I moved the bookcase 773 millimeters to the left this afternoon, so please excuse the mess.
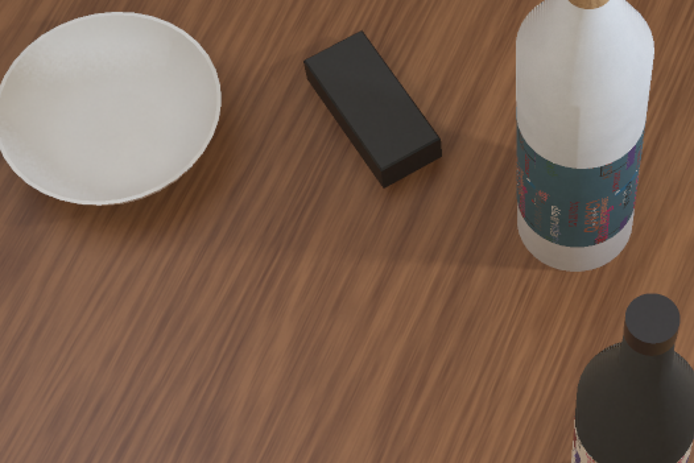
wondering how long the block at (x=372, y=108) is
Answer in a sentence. The longest visible dimension of the block at (x=372, y=108) is 121 millimeters.
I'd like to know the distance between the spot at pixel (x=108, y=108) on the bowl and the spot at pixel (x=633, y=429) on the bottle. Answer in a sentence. A straight line from the spot at pixel (x=108, y=108) on the bowl to the spot at pixel (x=633, y=429) on the bottle would be 555 millimeters long.
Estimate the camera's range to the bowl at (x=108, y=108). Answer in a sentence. The z-distance from the camera to the bowl at (x=108, y=108) is 1301 millimeters.
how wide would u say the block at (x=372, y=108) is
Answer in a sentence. The span of the block at (x=372, y=108) from edge to edge is 56 millimeters.
